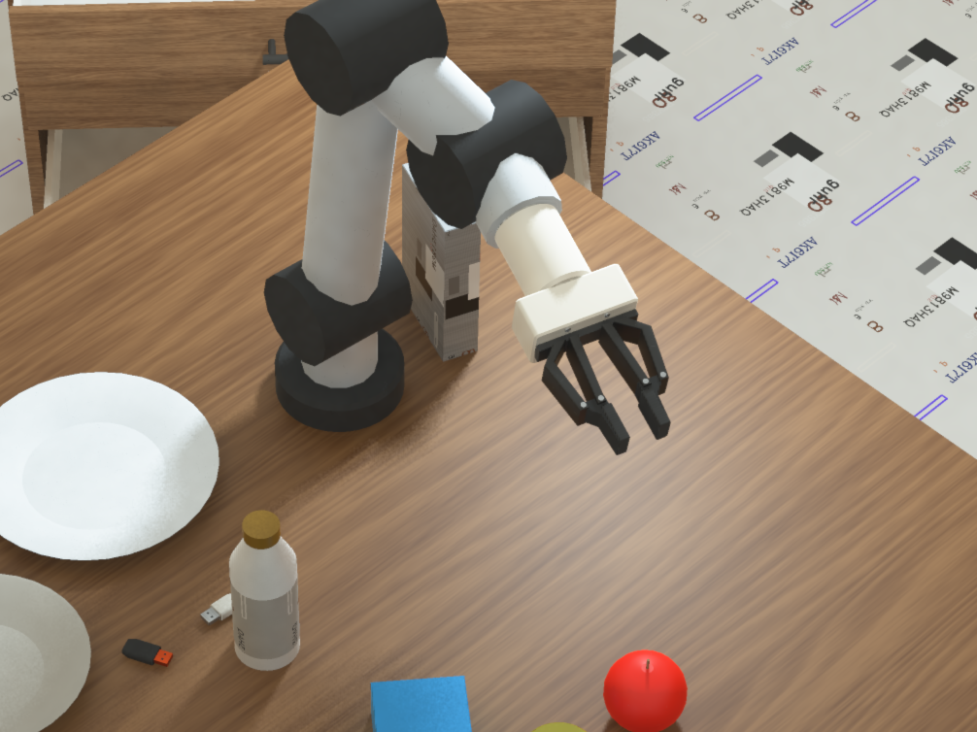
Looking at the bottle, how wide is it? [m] Around 0.05 meters
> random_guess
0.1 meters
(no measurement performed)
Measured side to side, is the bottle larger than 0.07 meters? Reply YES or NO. NO
